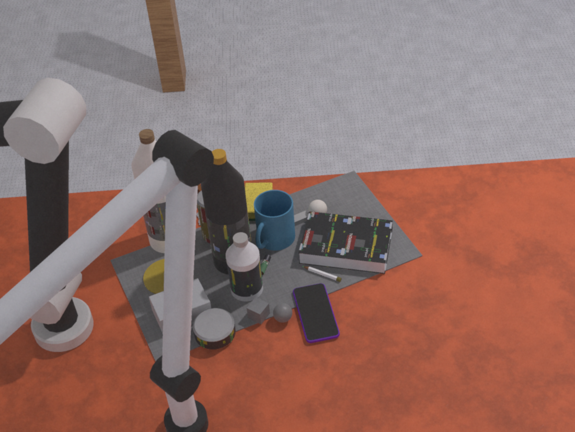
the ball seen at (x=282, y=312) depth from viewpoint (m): 1.8
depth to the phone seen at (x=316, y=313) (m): 1.8
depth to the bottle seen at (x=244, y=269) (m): 1.8
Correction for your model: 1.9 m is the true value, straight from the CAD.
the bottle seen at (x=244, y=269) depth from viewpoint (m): 1.9
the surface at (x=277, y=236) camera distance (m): 2
